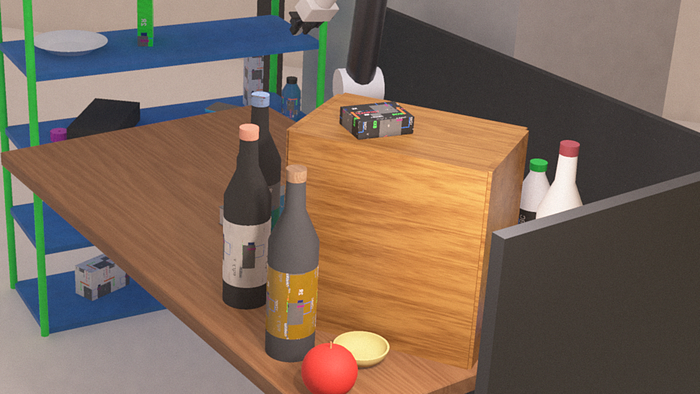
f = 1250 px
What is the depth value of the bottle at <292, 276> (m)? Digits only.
1.82

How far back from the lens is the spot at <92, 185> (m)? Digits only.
2.43

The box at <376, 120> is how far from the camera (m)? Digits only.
1.84

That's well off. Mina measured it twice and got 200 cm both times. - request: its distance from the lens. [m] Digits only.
2

